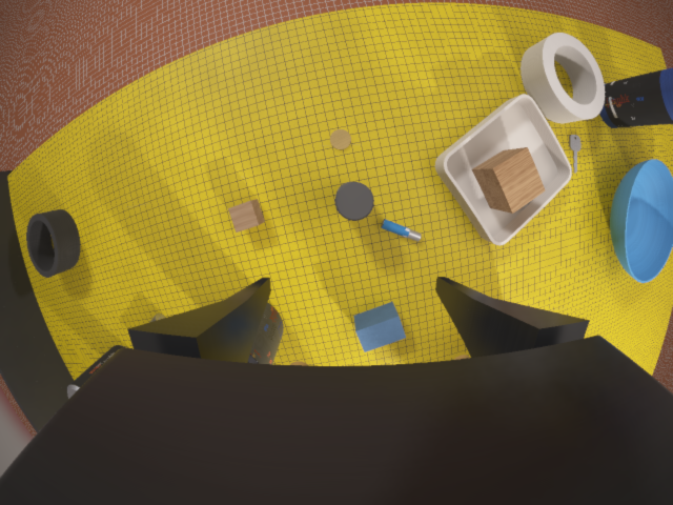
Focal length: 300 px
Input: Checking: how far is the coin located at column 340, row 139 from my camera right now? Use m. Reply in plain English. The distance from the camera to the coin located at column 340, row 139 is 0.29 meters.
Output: The depth is 0.29 meters.
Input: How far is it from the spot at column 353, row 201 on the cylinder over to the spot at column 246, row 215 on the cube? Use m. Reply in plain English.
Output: Straight line: 0.113 meters.
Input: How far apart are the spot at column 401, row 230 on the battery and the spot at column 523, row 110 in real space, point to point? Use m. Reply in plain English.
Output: 0.213 meters
